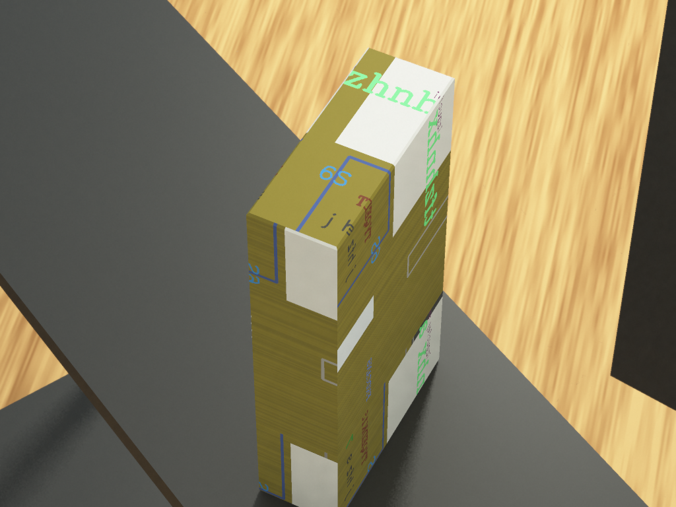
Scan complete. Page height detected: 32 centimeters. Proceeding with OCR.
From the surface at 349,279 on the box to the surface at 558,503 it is 16.5 centimeters.
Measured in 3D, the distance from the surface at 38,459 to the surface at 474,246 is 31.4 centimeters.
